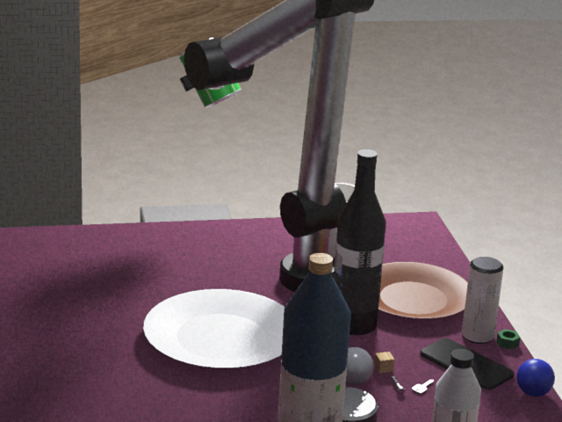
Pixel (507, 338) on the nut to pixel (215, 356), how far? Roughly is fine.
About 0.5 m
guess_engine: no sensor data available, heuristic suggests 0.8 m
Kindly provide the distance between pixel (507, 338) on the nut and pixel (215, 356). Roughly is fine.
About 0.5 m
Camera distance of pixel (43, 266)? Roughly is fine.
About 2.4 m
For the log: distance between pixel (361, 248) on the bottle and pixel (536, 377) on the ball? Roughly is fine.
About 0.3 m
